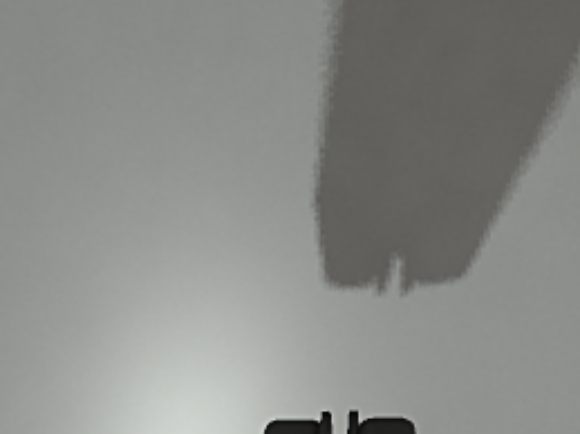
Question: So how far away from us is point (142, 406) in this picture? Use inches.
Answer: The camera is 5 inches from point (142, 406).

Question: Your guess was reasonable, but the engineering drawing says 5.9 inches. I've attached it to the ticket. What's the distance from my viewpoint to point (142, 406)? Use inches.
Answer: That's 5.9 inches.

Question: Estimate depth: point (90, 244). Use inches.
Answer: 5.2 inches.

